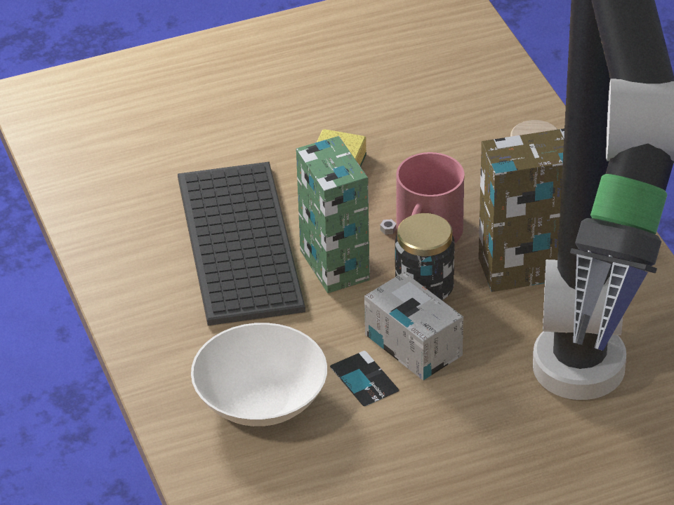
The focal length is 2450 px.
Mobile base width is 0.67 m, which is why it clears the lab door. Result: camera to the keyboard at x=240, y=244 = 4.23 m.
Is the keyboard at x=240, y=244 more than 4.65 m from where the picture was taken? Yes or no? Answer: no
